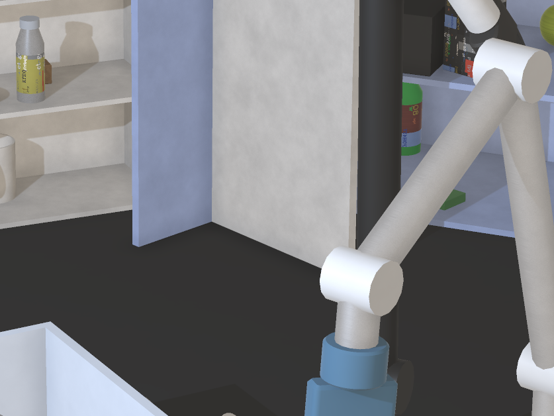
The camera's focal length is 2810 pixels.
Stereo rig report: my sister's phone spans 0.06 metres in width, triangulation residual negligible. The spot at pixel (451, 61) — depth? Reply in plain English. The spot at pixel (451, 61) sits about 4.25 metres away.
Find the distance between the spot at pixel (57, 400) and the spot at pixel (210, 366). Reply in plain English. ~0.46 metres
